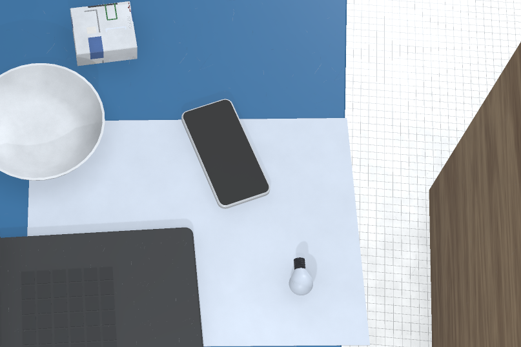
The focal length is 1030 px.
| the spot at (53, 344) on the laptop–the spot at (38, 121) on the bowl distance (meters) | 0.3 |
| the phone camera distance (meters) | 1.32 |
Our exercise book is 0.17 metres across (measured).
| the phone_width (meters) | 0.07 |
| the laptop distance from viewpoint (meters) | 1.22 |
